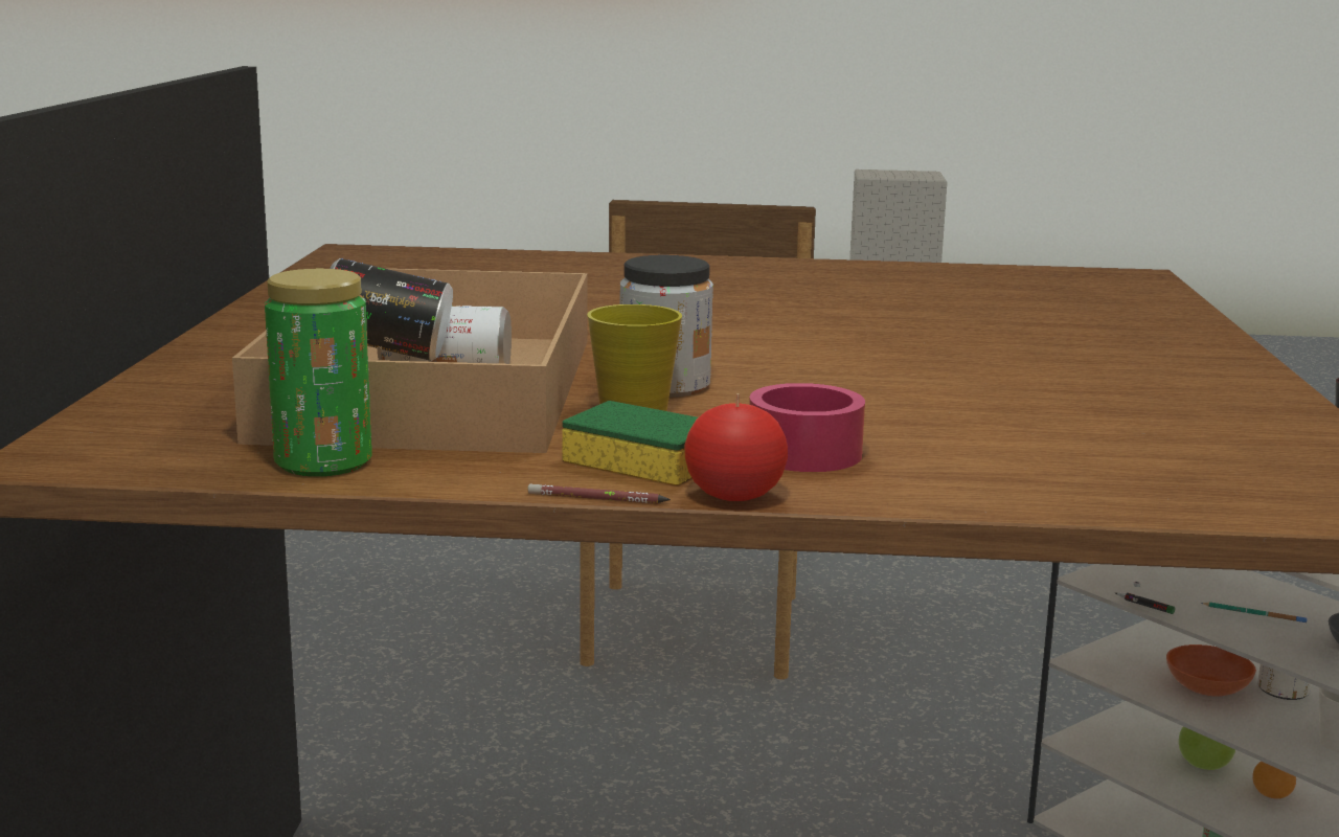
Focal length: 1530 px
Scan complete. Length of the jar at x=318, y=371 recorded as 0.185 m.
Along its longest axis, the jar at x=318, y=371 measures 0.185 m.
